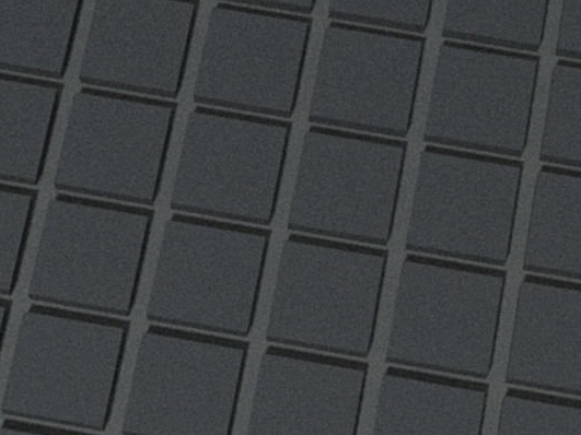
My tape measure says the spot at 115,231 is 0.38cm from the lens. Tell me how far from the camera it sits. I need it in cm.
Roughly 34.3cm. The 0.38cm figure must have the wrong number or unit.
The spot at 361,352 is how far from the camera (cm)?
33.6cm
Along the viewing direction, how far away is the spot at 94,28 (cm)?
35.5cm
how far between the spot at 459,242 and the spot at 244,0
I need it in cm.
5.5cm
